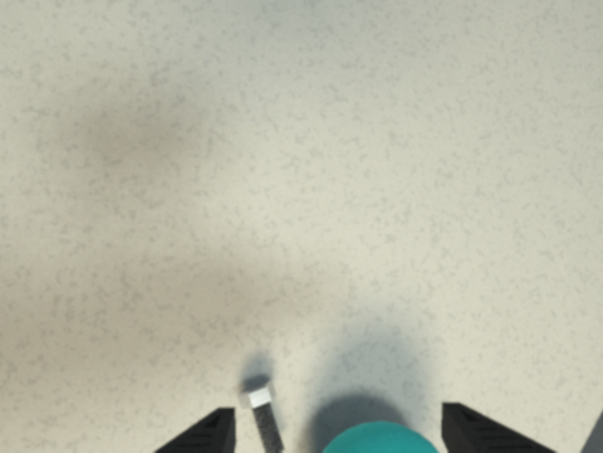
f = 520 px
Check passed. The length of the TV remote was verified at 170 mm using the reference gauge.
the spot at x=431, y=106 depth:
316 mm.
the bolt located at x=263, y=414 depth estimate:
245 mm.
